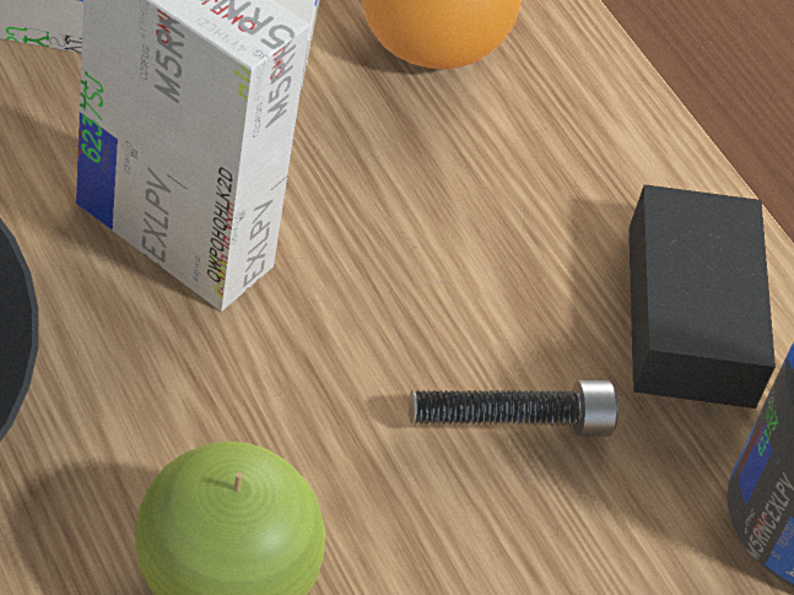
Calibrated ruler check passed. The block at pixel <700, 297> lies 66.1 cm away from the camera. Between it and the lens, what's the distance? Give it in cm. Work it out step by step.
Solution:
Depth ≈ 66.1 cm (from the question)
No estimate is needed, so the answer is 66.1 cm.
